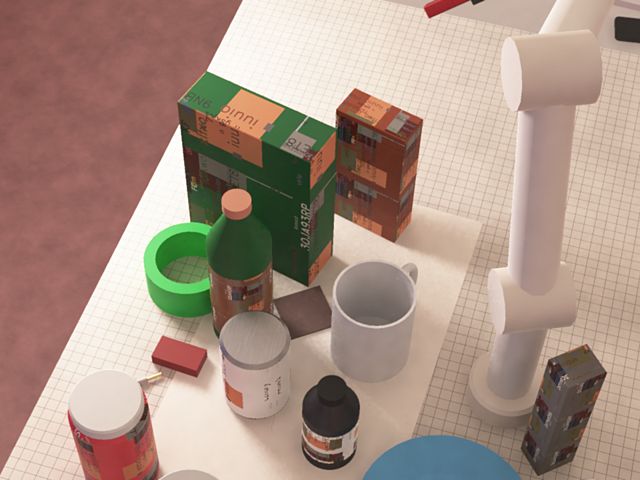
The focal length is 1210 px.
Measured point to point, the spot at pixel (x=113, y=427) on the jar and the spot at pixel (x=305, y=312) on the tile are 33 centimeters apart.
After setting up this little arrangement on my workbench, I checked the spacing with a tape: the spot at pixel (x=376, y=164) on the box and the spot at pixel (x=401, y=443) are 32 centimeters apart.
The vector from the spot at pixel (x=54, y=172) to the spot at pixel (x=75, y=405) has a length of 160 centimeters.
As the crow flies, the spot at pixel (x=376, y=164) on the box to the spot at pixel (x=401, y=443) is 32 centimeters.
